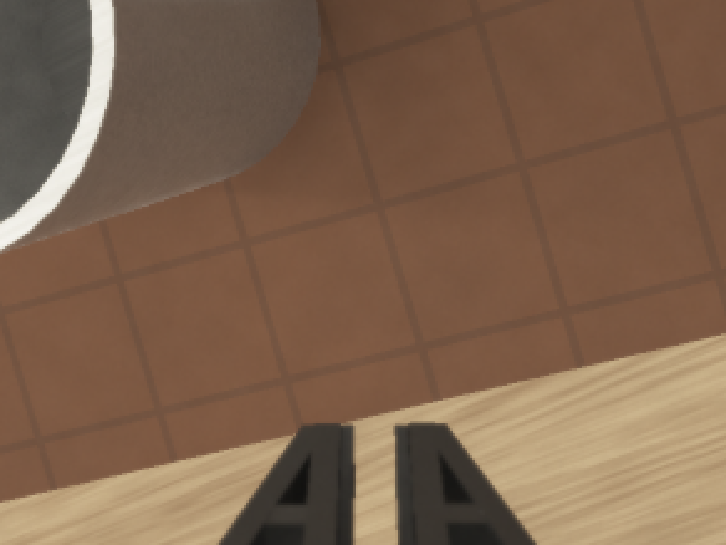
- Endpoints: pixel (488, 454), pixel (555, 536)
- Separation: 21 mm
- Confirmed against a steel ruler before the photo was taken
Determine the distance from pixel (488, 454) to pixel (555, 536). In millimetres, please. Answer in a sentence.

A straight line from pixel (488, 454) to pixel (555, 536) would be 21 mm long.

